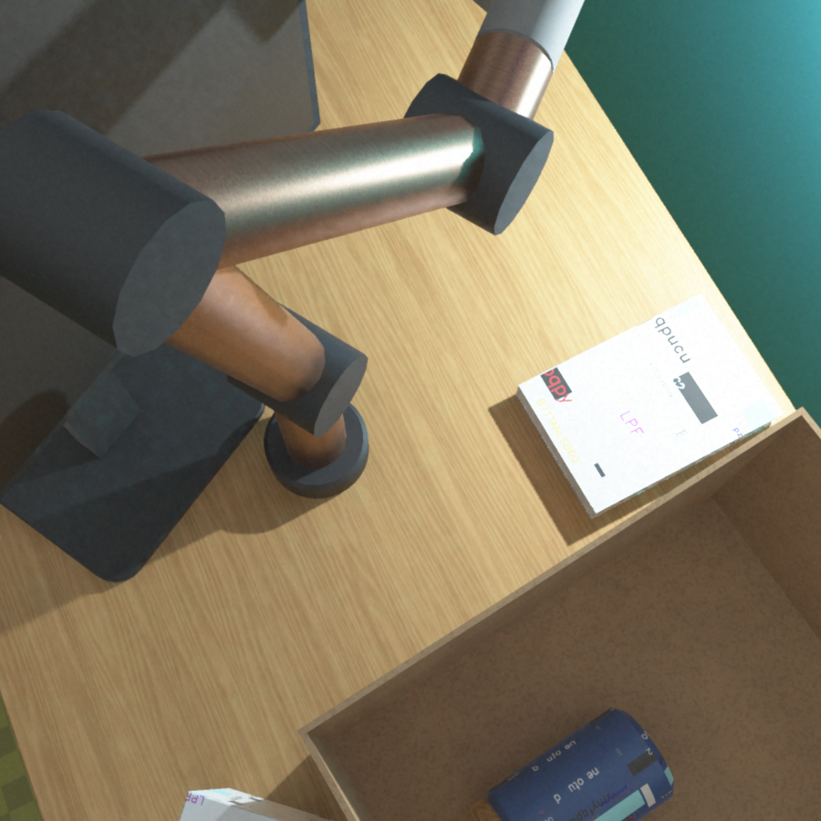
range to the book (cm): 91.6
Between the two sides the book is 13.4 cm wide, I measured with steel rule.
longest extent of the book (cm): 19.8
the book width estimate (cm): 13.4
